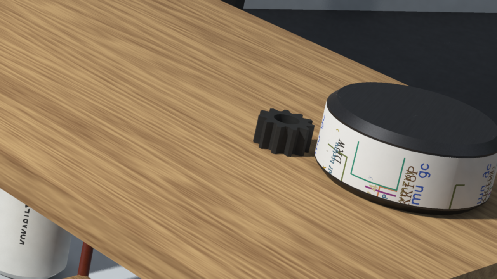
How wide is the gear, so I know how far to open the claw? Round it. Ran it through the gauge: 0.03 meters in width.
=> 0.03 meters.
